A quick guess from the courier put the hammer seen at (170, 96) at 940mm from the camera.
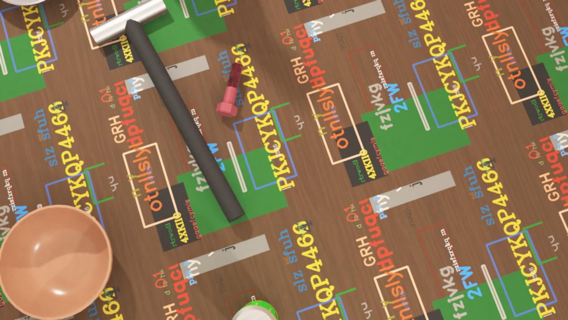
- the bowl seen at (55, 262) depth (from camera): 750mm
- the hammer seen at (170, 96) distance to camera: 775mm
